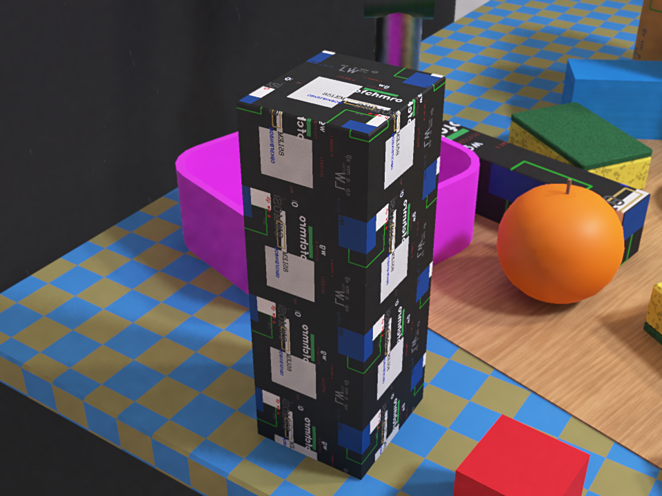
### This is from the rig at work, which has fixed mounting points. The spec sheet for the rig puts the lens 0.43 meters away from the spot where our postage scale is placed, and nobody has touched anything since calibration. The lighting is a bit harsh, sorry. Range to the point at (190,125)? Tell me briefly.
I'd estimate 0.941 meters.

